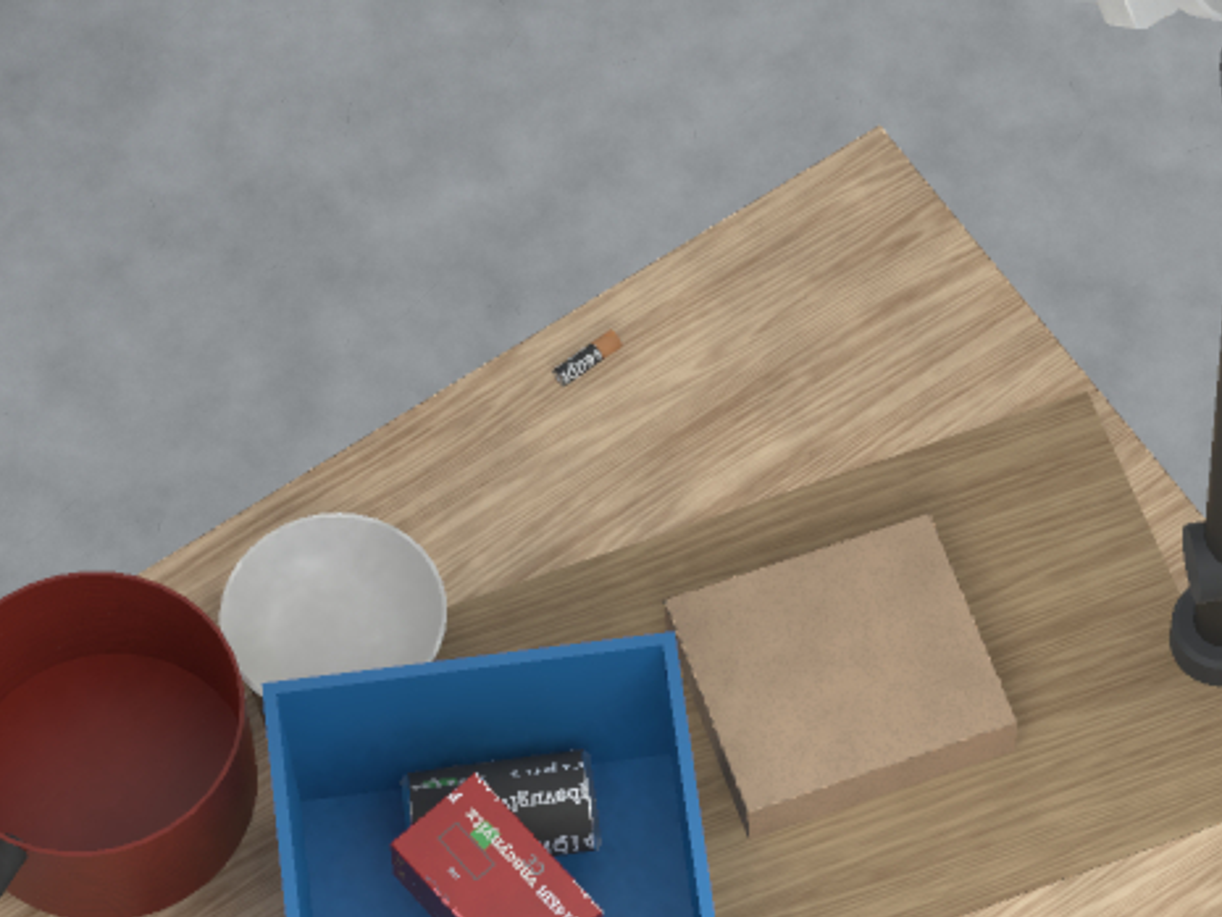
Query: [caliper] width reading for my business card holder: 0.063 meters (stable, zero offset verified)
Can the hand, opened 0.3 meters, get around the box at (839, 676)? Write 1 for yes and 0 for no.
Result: 1
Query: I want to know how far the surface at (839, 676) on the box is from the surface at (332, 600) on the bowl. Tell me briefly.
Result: Roughly 0.3 meters in a straight line.
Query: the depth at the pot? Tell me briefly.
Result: It's about 3.4 meters away.
